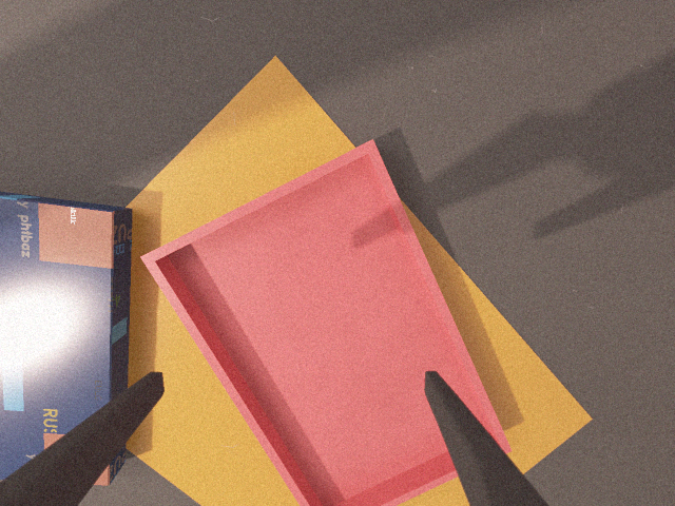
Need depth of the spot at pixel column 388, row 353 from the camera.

24.3cm

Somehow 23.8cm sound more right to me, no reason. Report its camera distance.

24.3cm

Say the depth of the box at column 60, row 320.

20.4cm

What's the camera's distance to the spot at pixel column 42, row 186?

21cm

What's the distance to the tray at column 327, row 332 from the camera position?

23.7cm

